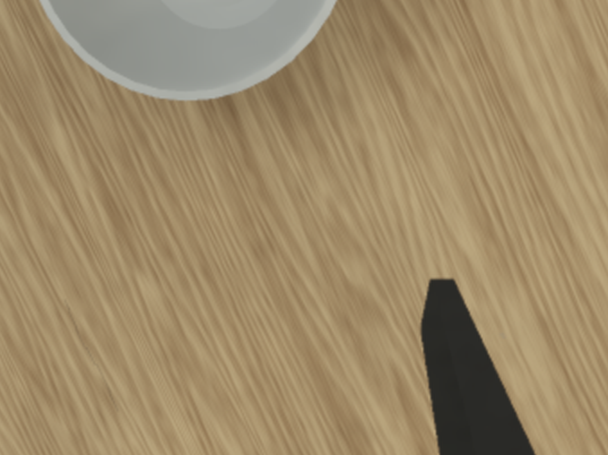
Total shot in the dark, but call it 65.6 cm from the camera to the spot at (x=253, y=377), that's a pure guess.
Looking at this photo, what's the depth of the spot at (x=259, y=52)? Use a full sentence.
The camera is separated from the spot at (x=259, y=52) by 23.4 cm.
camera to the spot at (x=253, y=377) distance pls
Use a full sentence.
Measured from the camera, the spot at (x=253, y=377) is 28.5 cm away.
